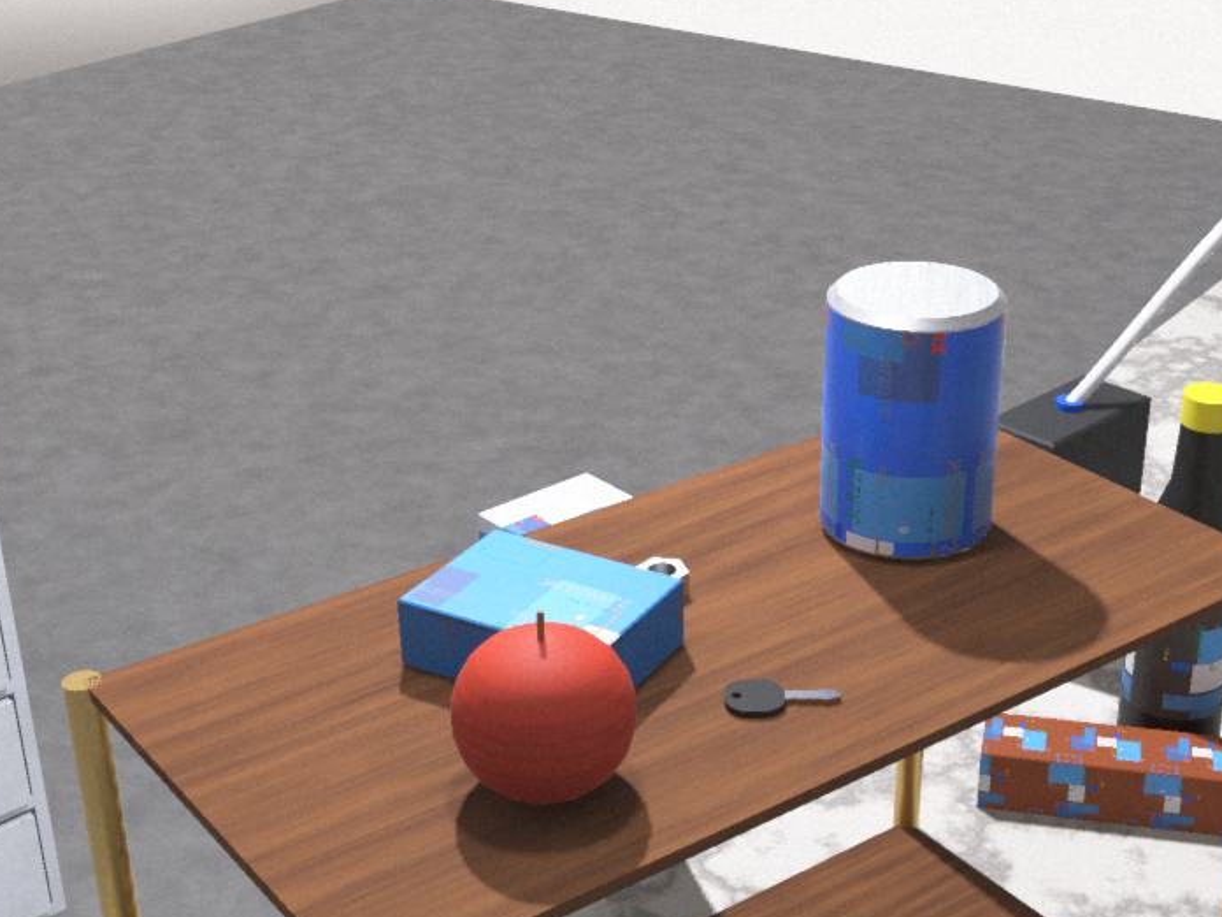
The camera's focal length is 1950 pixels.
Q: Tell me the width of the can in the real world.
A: 71 mm
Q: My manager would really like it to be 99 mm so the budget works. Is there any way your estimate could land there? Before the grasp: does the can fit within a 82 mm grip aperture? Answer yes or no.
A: yes
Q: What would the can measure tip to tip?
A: 124 mm
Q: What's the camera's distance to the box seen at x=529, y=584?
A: 744 mm
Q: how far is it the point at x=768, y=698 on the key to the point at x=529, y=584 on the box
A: 102 mm
